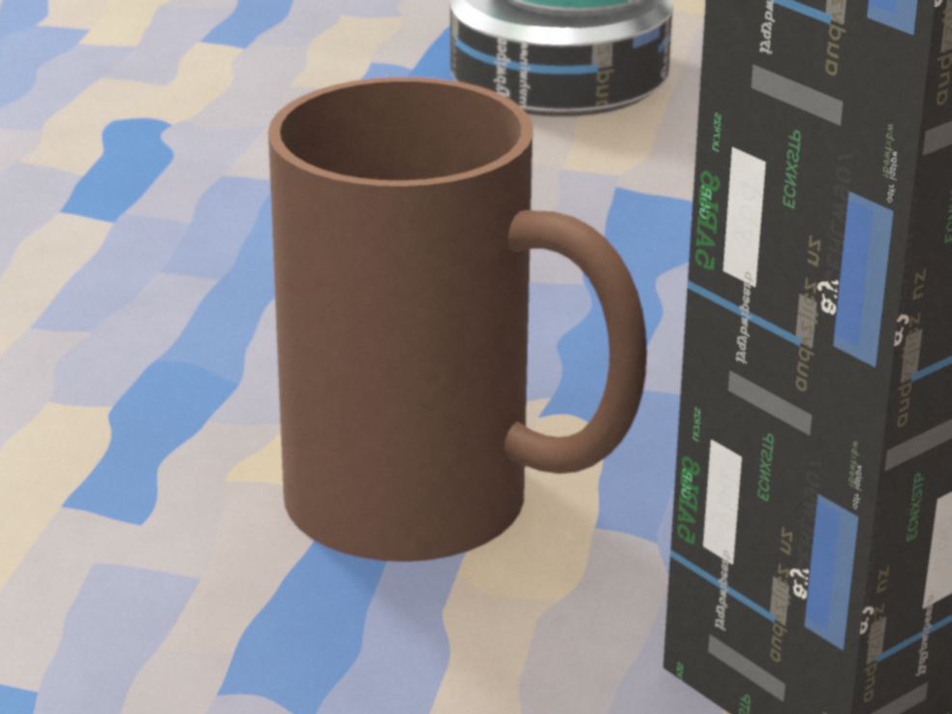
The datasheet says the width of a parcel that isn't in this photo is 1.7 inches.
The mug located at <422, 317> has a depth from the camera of 22.9 inches.
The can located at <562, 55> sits 33.5 inches from the camera.
